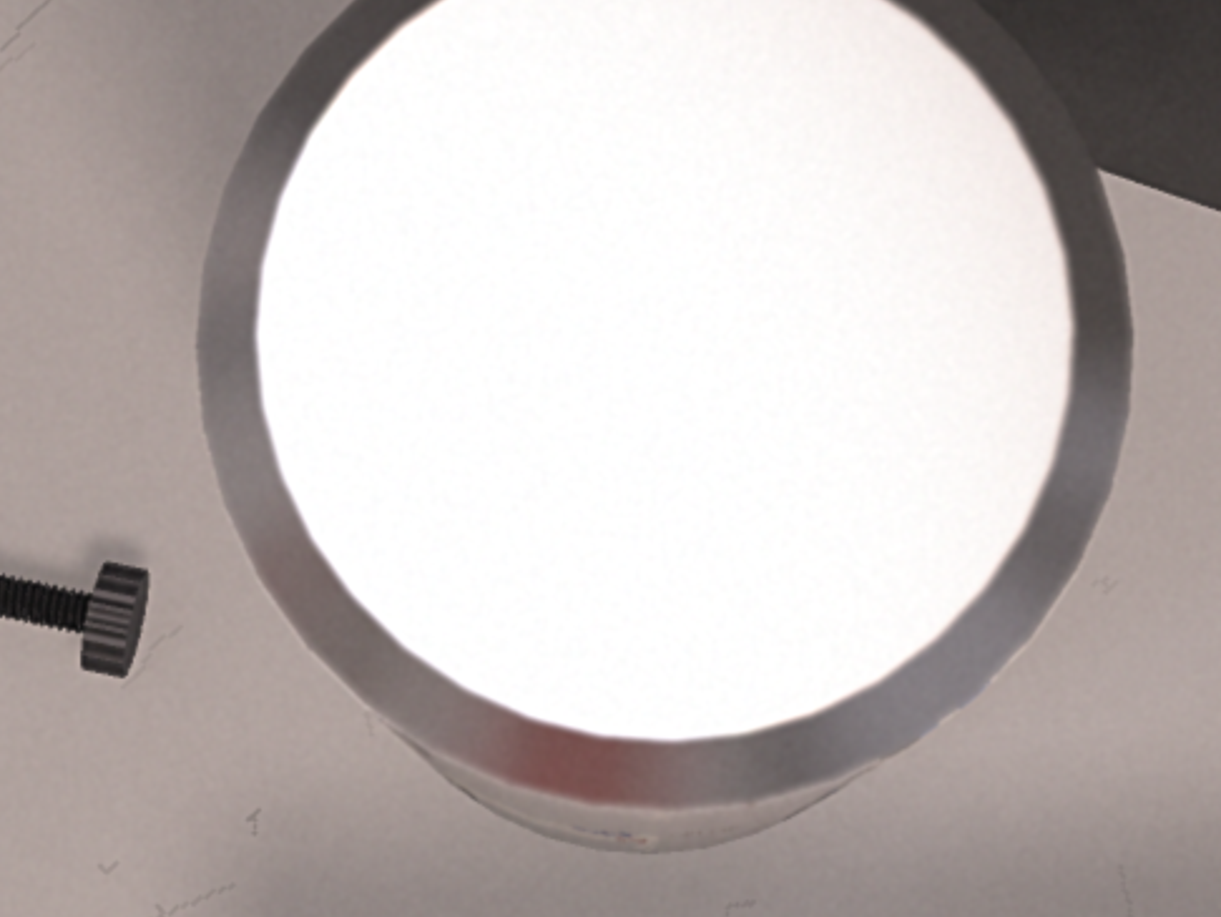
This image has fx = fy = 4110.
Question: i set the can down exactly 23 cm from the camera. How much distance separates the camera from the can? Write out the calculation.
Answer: Distance = 23.0 cm (given)
So the depth is 23.0 cm.
